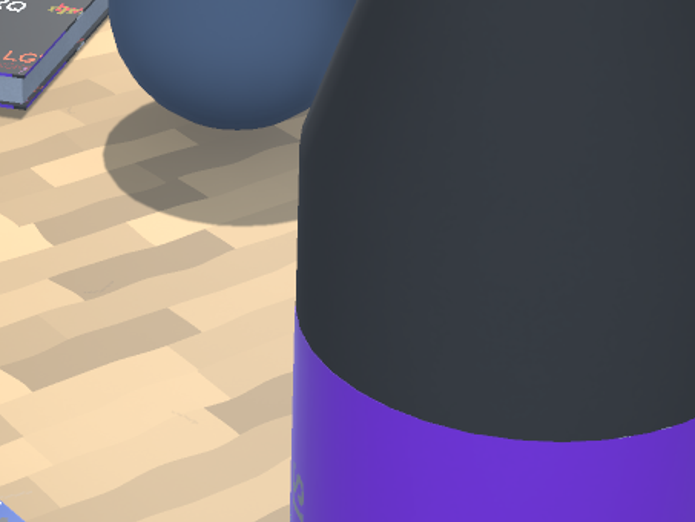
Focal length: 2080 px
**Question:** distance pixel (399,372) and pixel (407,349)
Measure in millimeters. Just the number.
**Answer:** 4

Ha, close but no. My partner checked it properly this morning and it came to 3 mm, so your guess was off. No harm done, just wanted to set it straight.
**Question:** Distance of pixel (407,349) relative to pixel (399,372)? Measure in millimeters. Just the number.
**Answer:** 3

